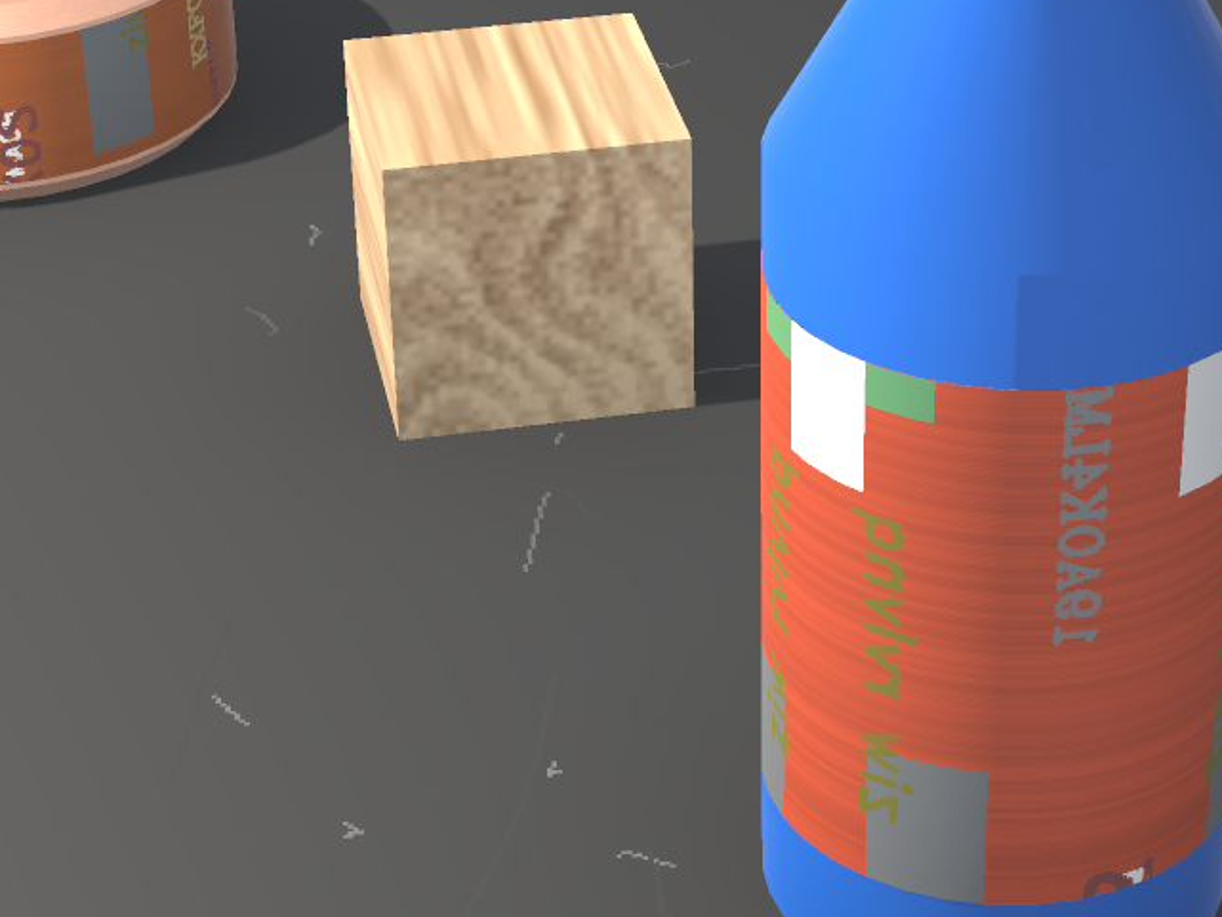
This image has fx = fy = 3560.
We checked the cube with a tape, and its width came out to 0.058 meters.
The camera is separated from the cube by 0.572 meters.
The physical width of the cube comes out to 0.058 meters.
